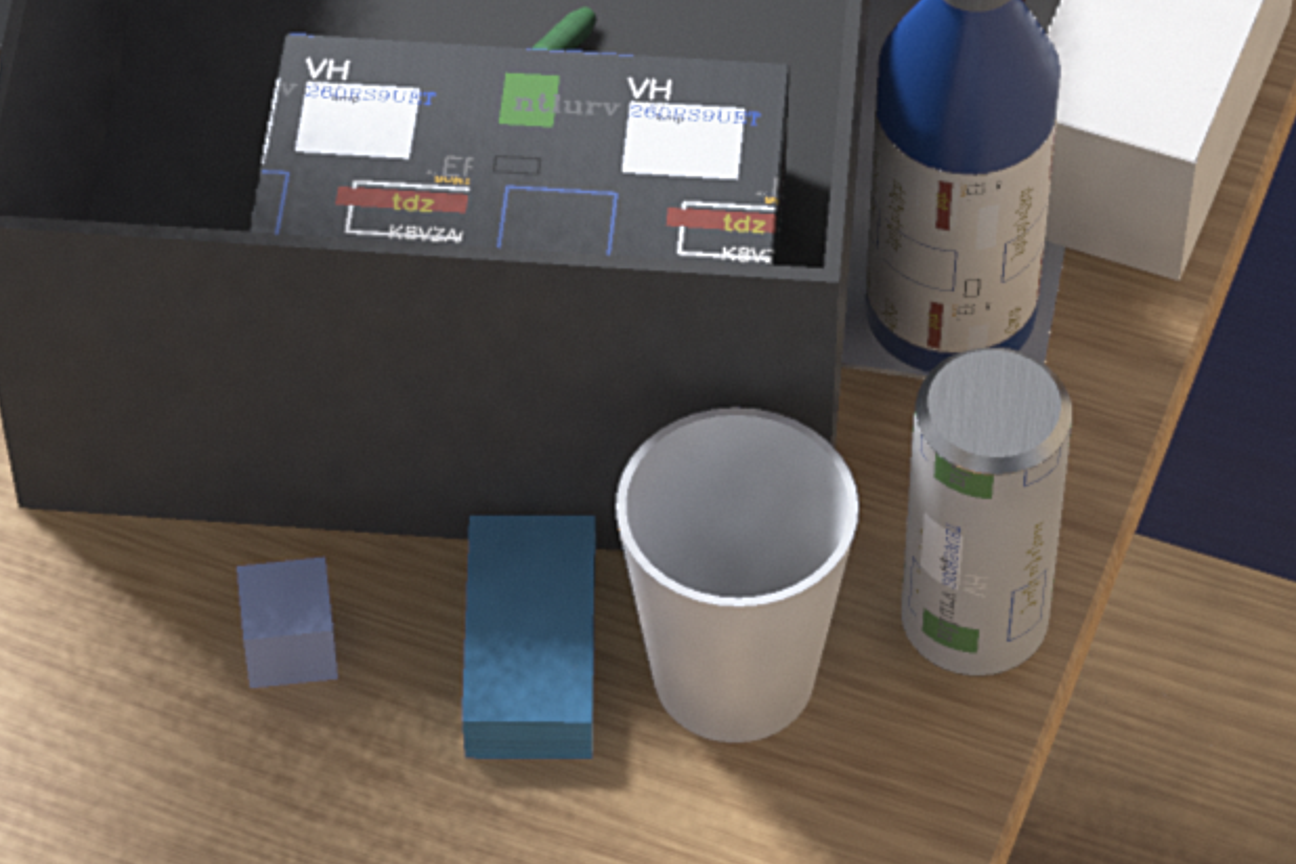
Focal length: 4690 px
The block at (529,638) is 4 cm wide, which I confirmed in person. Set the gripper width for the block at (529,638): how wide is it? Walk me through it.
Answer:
Physical size = 4.0 cm (as stated)
So the width is 4.0 cm.
